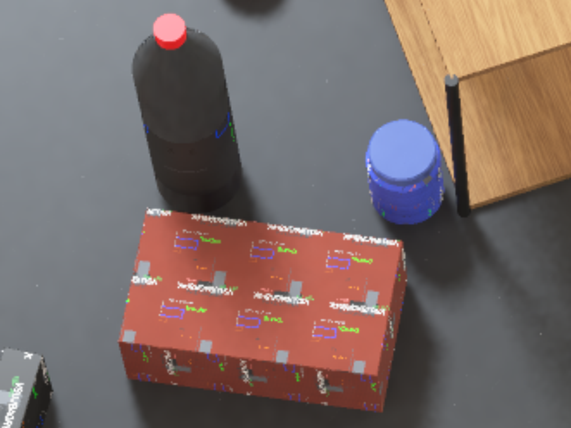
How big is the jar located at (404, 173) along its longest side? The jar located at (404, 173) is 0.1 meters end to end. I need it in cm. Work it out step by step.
Physical span = 10.0 cm (given)
So the length is 10.0 cm.
